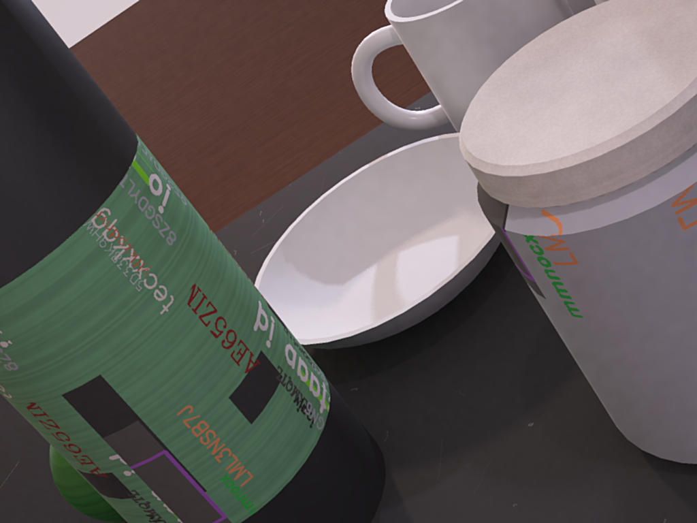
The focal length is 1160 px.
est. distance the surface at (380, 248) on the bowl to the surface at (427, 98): 14 cm
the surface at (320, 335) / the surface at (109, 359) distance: 17 cm
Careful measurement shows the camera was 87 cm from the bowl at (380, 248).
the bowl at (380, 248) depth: 87 cm
